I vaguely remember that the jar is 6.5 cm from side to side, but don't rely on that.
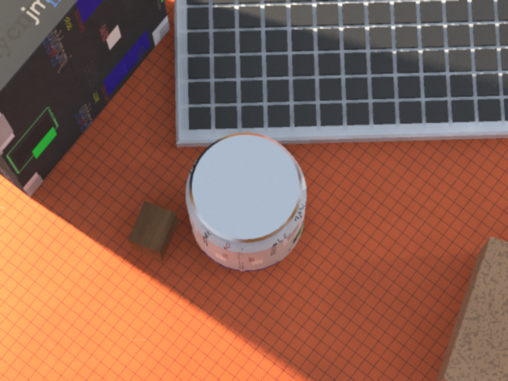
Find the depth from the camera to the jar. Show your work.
Physical size: about 8.0 cm
Opposite edges: (186, 202), (305, 202)
Size in the image = 305 - 186 = 119 px
Focal length: about 1530 px
Depth = focal length * physical size / size in the image = 1530 * 8.0 / 119 = 102.9 cm
